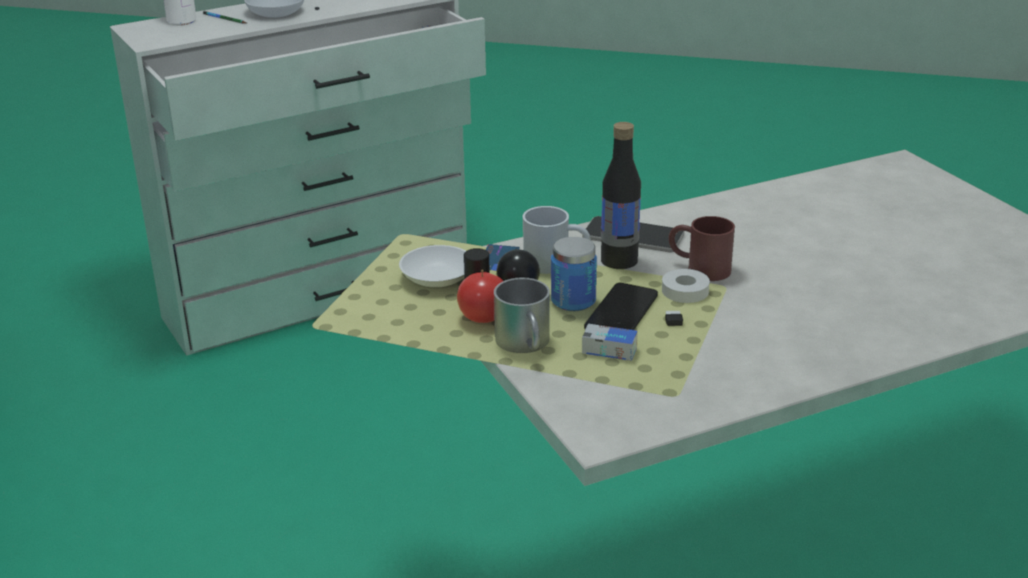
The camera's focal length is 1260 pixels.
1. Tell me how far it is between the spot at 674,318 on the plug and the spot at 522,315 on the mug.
Somewhere around 0.24 metres.
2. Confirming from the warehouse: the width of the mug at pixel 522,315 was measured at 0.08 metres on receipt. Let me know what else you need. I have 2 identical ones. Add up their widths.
Going by the figure you gave, it's 0.16 metres.
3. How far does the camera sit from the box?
The camera is 1.83 metres from the box.
